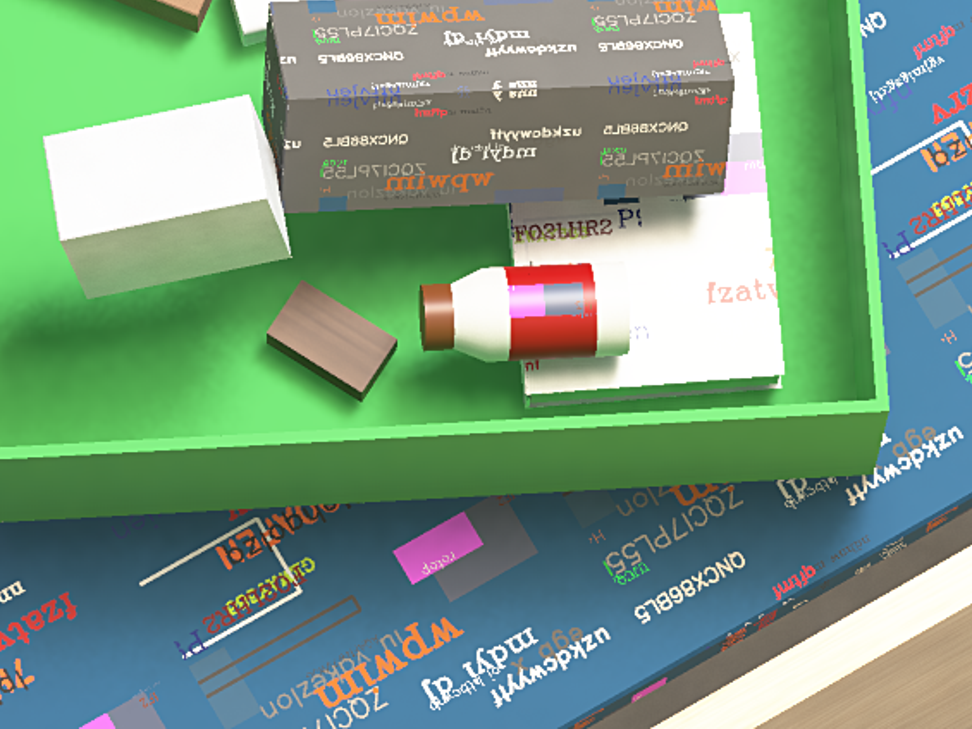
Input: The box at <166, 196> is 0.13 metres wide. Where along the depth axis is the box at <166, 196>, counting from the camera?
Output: 5.65 metres from the camera.
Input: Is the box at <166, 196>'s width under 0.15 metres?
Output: yes
